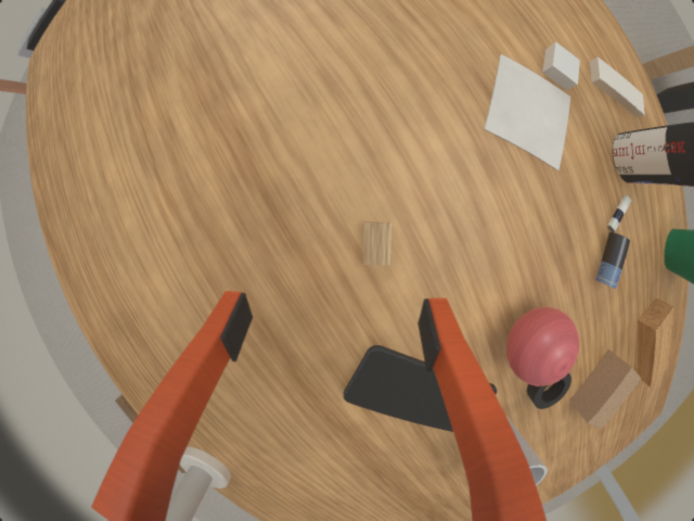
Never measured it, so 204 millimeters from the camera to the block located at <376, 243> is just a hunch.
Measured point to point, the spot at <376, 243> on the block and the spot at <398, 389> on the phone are 134 millimeters apart.
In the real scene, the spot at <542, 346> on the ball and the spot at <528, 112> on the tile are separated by 185 millimeters, point to point.
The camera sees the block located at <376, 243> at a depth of 190 millimeters.
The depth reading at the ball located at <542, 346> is 151 millimeters.
